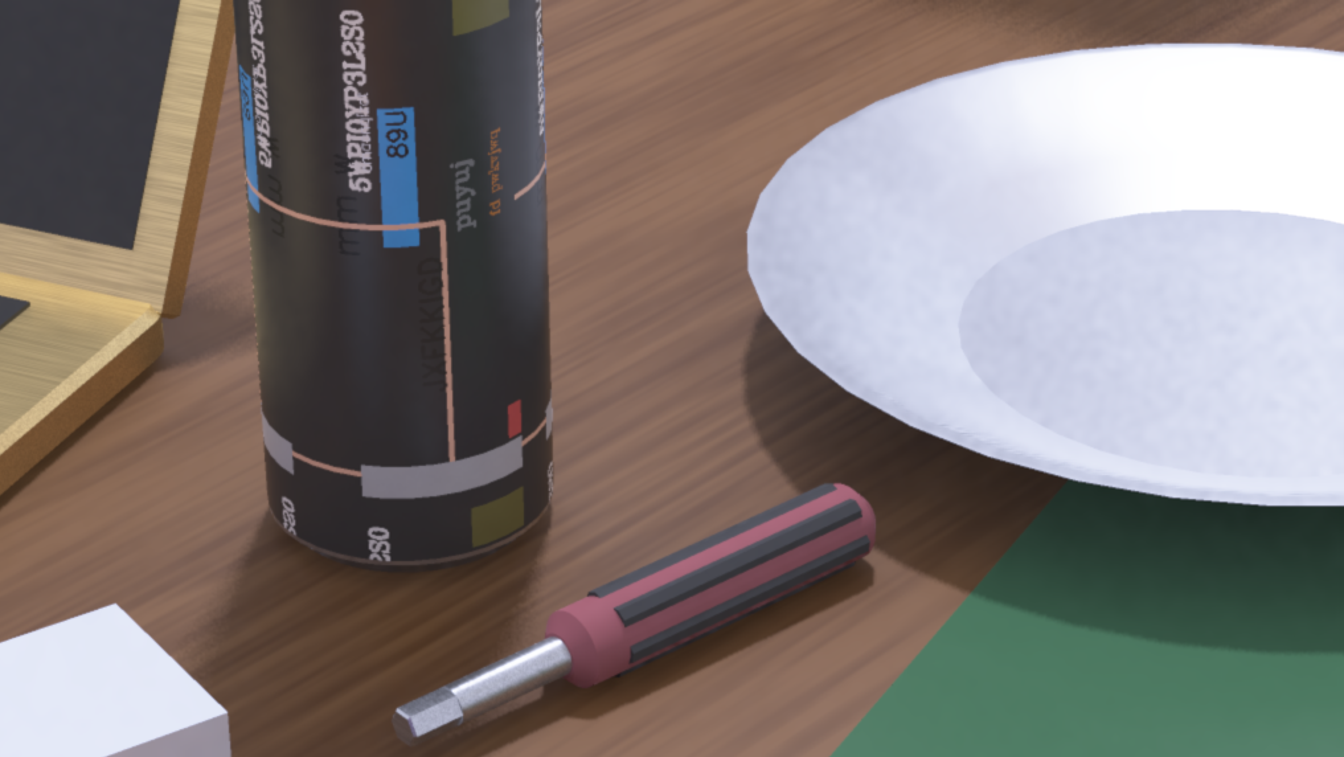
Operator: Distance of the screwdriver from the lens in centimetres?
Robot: 64.5 cm
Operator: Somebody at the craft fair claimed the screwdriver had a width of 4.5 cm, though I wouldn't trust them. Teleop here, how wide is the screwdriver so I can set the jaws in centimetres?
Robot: 1.5 cm
